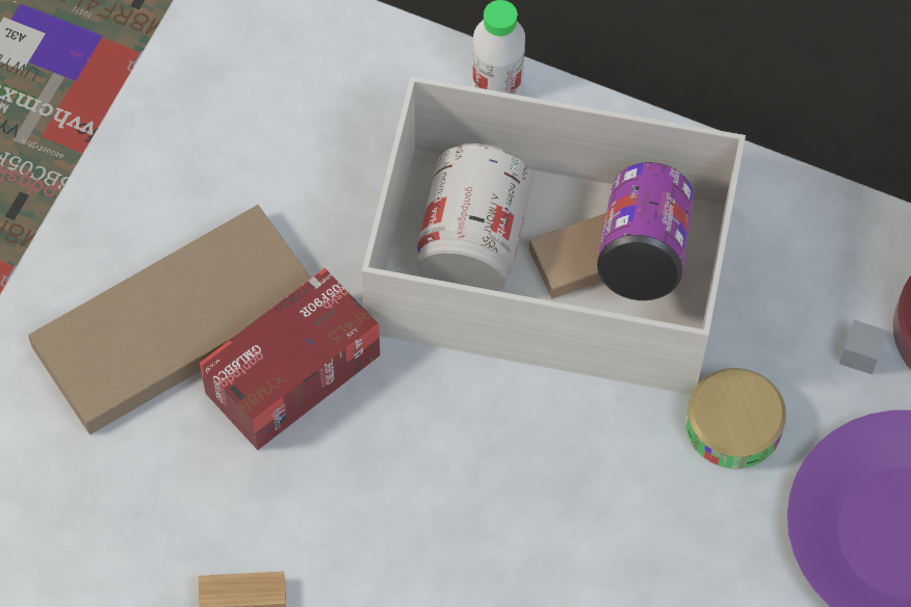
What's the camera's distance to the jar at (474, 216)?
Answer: 7.3 feet.
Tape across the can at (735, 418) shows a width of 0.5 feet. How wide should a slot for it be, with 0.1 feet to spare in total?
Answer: 0.6 feet.
